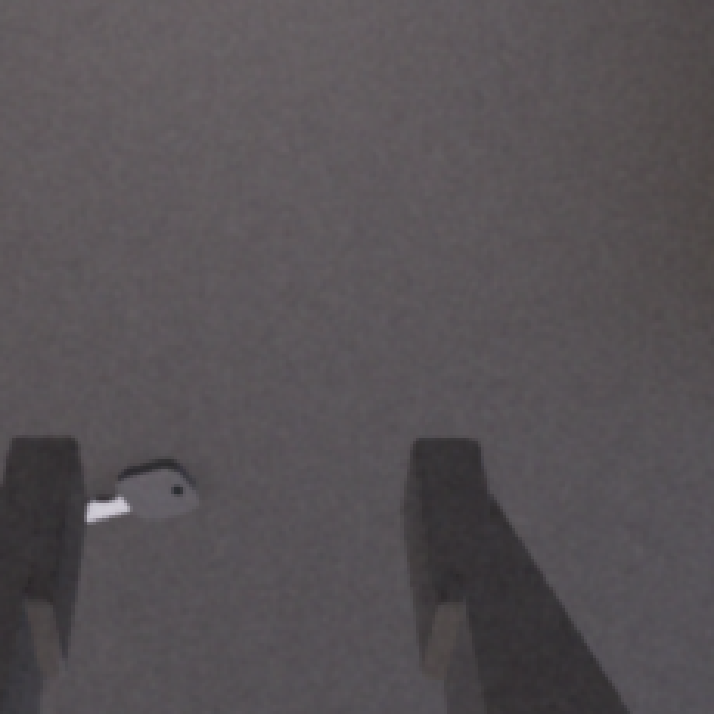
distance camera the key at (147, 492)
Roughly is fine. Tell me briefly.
30 centimetres from the camera.
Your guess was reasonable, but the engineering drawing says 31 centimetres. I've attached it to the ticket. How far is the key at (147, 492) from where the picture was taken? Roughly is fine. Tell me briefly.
31 centimetres from the camera.
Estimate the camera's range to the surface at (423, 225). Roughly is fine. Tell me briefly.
Depth: 25 centimetres.
